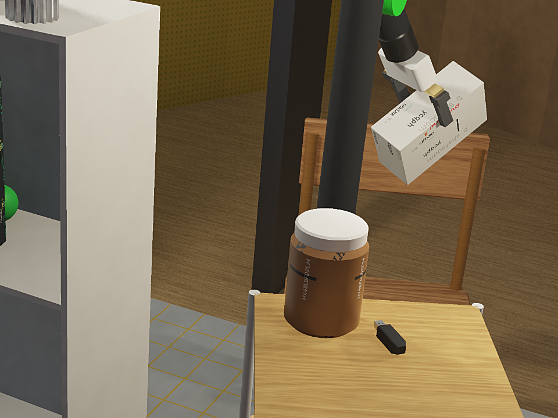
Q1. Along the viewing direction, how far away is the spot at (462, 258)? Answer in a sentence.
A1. Along the camera's viewing axis, the spot at (462, 258) is 241 cm out.

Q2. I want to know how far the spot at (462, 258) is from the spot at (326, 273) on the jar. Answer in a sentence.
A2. The direct distance between the spot at (326, 273) on the jar and the spot at (462, 258) works out to 156.4 cm.

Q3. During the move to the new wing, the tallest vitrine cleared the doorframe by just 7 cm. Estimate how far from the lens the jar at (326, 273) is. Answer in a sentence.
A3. The depth of the jar at (326, 273) is 89.7 cm.

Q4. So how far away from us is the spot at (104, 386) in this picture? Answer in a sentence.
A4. Along the camera's viewing axis, the spot at (104, 386) is 109.4 cm out.

